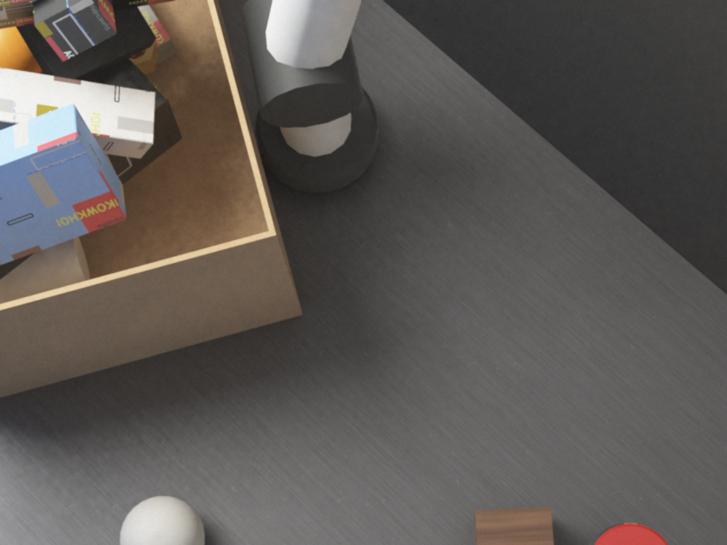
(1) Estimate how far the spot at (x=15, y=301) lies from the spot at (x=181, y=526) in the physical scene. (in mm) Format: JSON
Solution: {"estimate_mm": 233}
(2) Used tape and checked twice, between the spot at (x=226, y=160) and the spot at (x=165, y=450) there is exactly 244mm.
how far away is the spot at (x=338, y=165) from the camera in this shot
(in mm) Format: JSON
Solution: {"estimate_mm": 1242}
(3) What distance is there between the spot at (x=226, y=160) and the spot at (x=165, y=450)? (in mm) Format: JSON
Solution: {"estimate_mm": 244}
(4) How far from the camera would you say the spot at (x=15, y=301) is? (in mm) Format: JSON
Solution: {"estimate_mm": 1038}
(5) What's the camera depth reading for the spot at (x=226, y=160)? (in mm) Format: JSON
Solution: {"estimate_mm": 1280}
